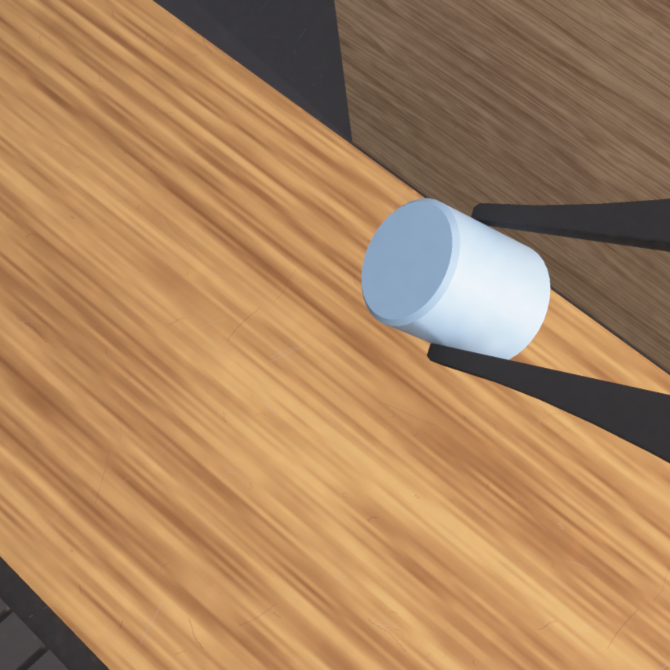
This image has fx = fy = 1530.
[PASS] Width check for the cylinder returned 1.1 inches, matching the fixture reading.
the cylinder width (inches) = 1.1
